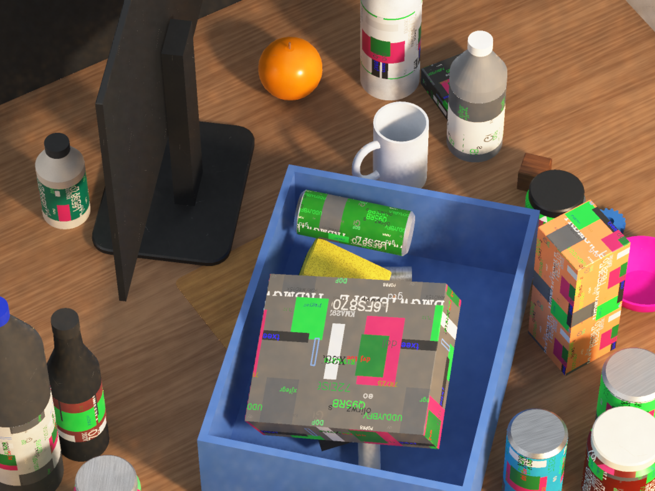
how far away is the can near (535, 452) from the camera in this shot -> Approx. 2.67 m
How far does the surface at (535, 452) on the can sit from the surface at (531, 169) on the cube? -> Approx. 0.48 m
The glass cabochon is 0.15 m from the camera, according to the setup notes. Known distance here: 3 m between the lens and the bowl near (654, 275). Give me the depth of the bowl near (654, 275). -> 3 m
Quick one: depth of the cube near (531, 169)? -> Approx. 3.06 m
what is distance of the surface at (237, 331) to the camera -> Approx. 2.81 m
